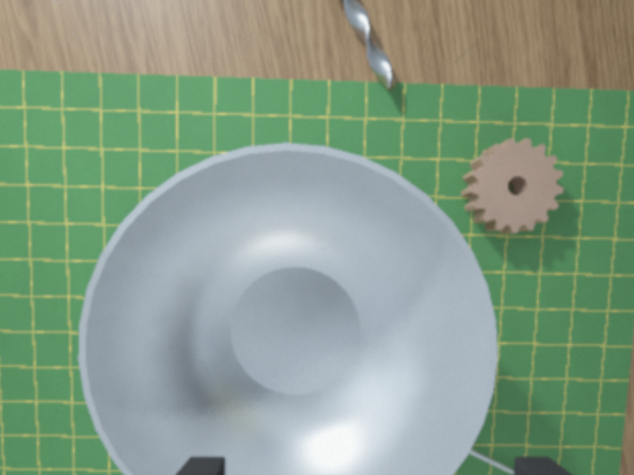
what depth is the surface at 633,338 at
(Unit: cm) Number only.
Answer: 25.1
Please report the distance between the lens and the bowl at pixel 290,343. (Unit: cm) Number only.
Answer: 24.7
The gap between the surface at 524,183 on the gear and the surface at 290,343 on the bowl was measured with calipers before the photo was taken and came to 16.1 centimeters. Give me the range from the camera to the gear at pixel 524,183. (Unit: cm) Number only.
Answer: 24.1
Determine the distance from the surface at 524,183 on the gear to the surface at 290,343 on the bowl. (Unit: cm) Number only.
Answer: 16.1
